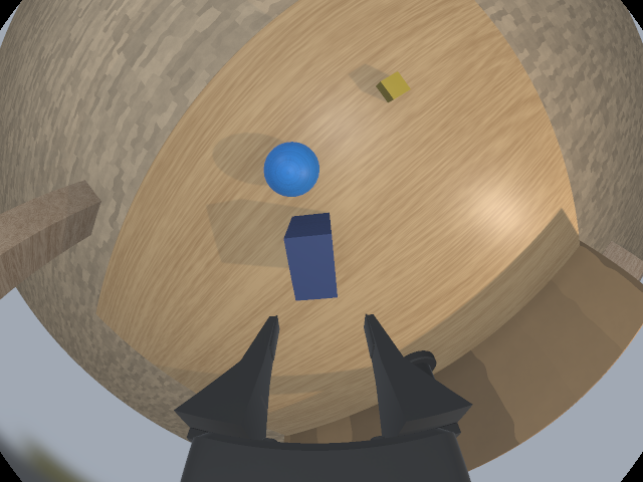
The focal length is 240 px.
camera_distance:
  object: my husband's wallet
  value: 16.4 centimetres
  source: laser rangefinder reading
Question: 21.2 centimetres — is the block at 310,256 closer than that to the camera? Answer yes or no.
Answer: no

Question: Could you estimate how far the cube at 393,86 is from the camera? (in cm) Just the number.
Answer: 22.4

